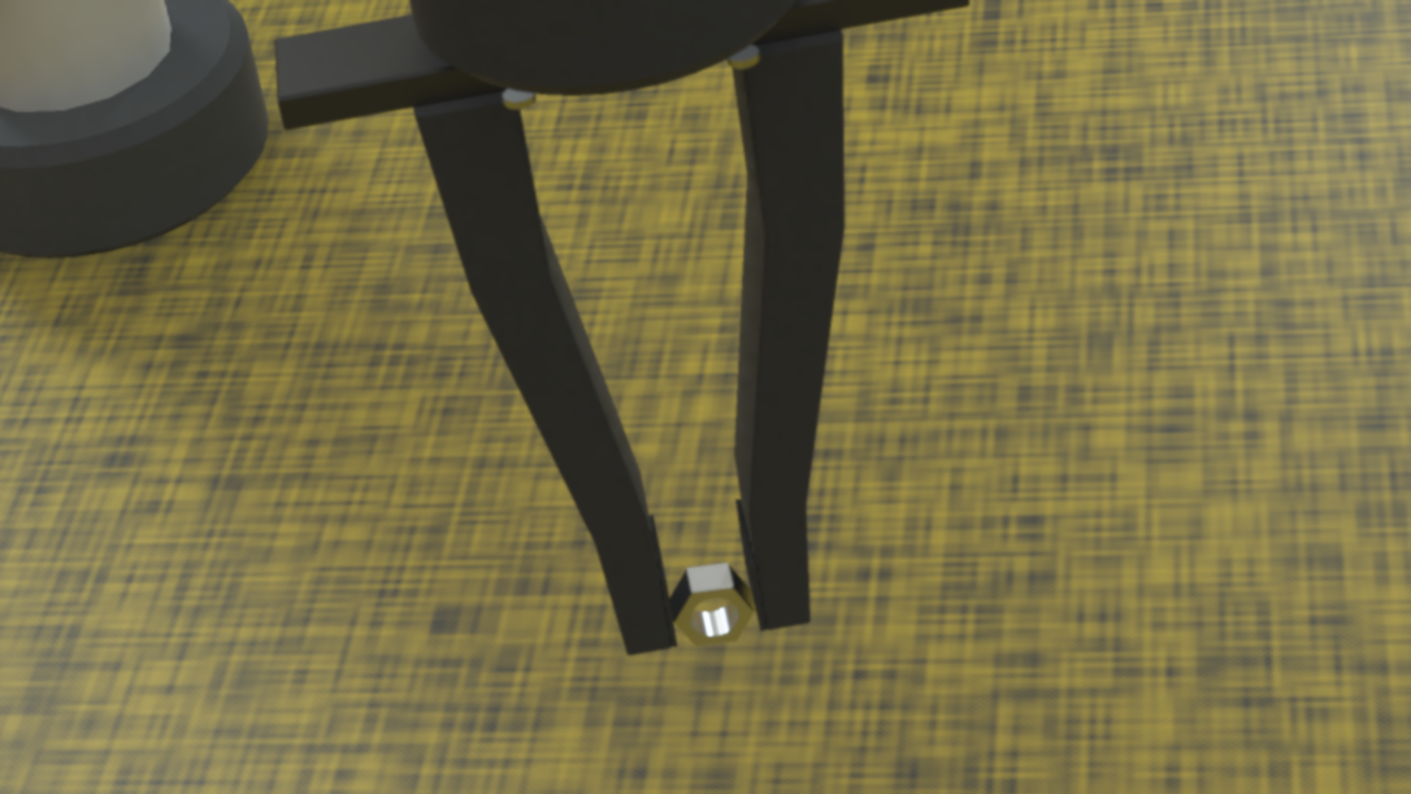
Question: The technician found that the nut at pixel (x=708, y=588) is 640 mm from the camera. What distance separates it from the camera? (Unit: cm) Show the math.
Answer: Distance = 64.0 cm (your figure)
No estimate is needed, so the answer is 64.0 cm.
